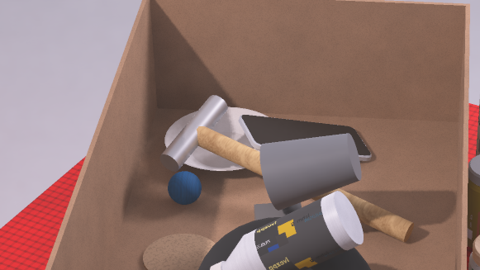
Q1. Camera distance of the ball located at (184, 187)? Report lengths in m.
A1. 1.87 m.

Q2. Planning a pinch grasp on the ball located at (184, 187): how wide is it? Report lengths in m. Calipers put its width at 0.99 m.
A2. That 0.99 m doesn't fit this picture. I'd estimate 0.04 m.

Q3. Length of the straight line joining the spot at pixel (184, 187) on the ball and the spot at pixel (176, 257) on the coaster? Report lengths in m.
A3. 0.1 m.

